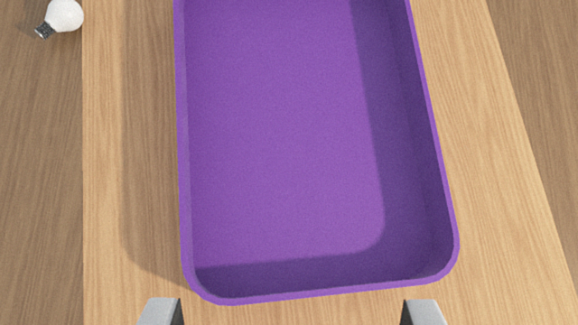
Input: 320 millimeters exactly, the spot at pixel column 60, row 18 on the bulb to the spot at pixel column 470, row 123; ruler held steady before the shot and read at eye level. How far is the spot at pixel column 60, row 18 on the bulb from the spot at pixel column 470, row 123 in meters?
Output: 0.32 meters.
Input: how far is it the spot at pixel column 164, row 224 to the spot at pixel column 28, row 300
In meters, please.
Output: 0.094 meters.
